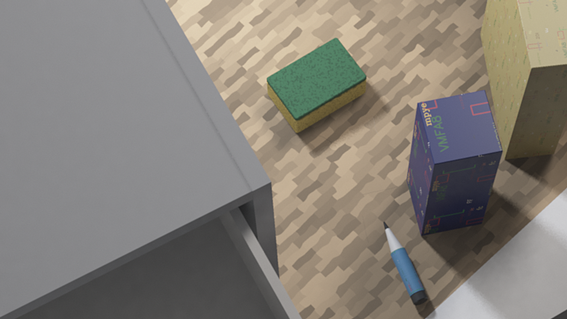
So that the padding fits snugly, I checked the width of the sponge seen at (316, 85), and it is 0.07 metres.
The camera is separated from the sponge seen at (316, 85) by 1.51 metres.
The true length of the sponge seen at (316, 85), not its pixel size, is 0.1 metres.
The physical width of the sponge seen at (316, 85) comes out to 0.07 metres.
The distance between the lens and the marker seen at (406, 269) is 1.45 metres.
